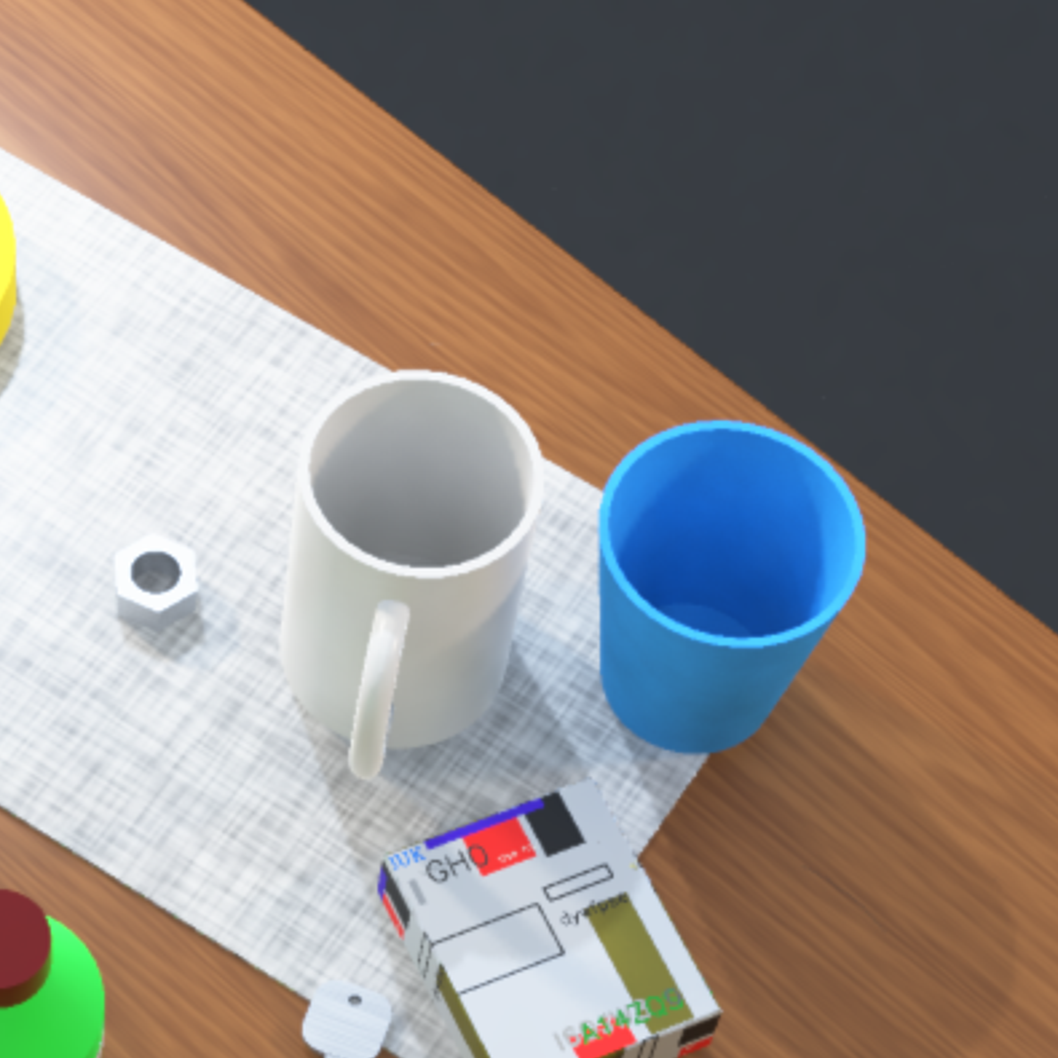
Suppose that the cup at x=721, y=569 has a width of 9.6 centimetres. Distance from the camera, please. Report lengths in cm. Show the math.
Real span ≈ 9.6 cm (as stated)
Opposite edges: (601, 587), (853, 587)
Span in pixels = 853 - 601 = 252 px
Focal length ≈ 3650 px
Distance = focal length · real span / span in pixels = 3650 · 9.6 / 252 = 139.0 cm
